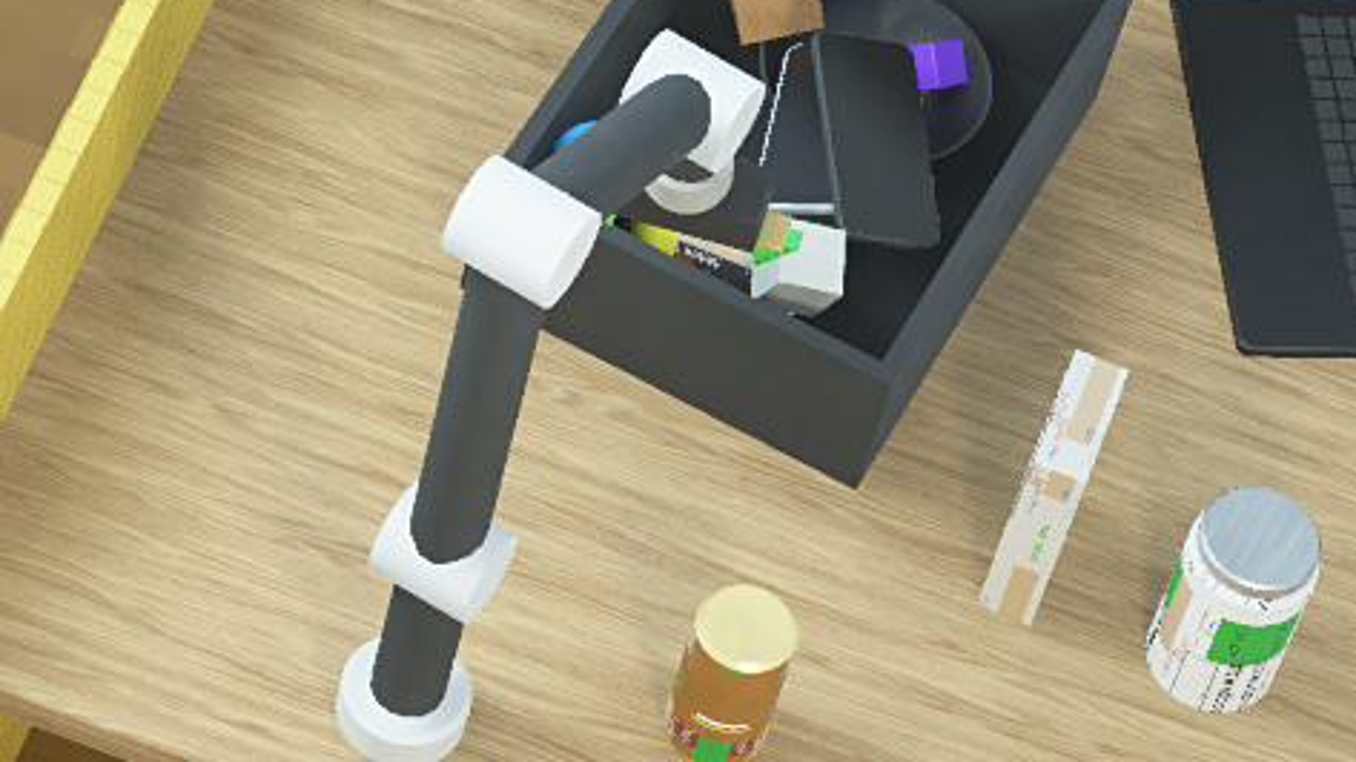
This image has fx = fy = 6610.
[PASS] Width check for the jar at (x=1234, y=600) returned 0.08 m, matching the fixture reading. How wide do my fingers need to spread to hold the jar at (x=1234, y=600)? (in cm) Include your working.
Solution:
Real size ≈ 8.0 cm (given)
There's nothing to calculate: the width is 8.0 cm.
